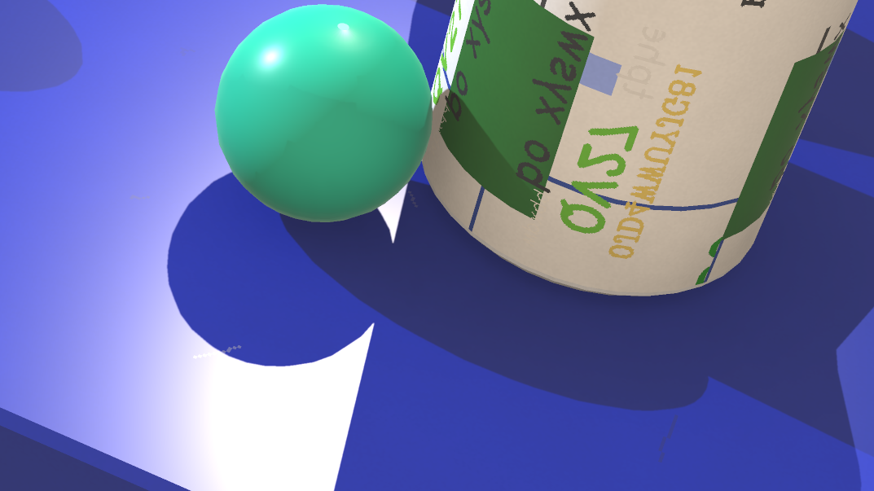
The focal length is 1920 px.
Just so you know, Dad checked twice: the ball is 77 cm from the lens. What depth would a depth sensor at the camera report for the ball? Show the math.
Distance = 77.0 cm (given)
There's nothing to calculate: the depth is 77.0 cm.
